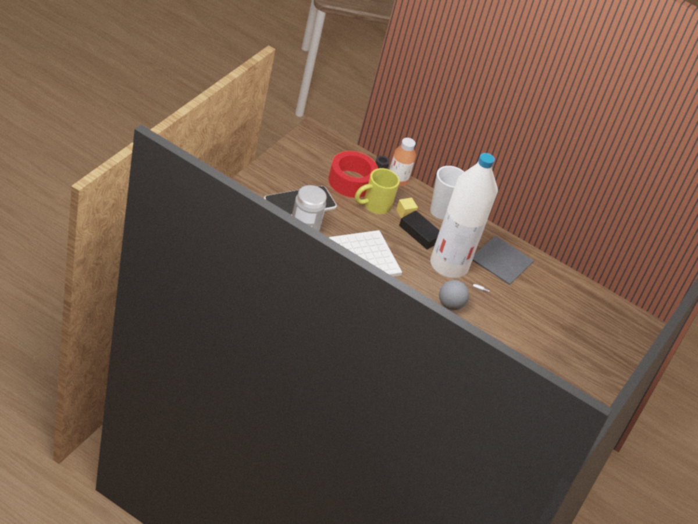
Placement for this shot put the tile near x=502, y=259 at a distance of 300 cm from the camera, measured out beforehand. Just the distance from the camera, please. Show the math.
Distance from the camera ≈ 300.0 cm (from the question)
No estimate is needed, so the answer is 300.0 cm.
